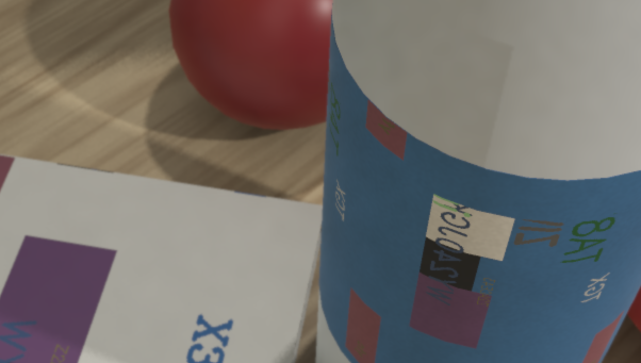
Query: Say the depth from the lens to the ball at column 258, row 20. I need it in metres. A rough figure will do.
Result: 0.25 meters
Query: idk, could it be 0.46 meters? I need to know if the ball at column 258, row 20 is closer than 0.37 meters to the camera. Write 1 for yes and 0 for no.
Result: 1
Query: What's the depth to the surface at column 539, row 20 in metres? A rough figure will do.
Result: 0.12 meters
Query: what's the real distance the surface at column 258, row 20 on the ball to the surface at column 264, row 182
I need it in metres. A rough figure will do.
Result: 0.05 meters
